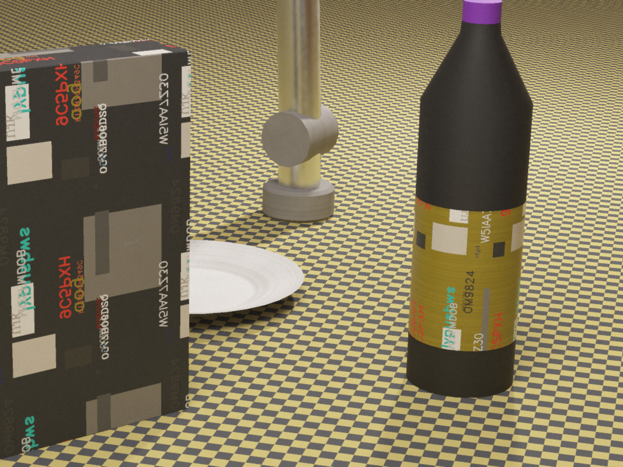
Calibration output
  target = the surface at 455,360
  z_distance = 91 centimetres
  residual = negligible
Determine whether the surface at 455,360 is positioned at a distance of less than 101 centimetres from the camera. Yes.
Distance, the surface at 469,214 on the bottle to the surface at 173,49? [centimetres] Roughly 19.7 centimetres.
